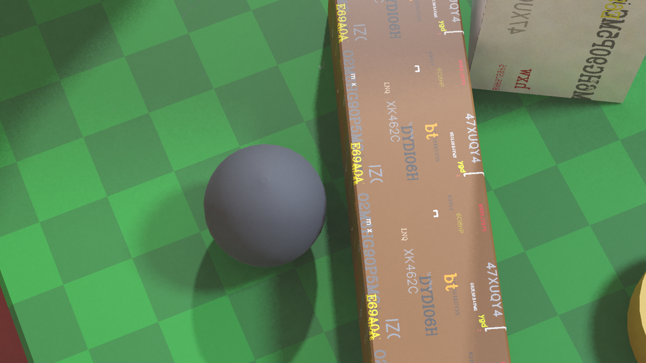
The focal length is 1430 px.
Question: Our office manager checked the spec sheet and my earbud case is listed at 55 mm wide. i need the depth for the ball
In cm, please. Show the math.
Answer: Actual size ~ 4.2 cm
Edge pixels: (221, 248), (308, 162)
Apparent size = sqrt((308 - 221)**2 + (248 - 162)**2) = 122 px
Depth = focal length * actual size / apparent size = 1430 * 4.2 / 122 = 49.2 cm
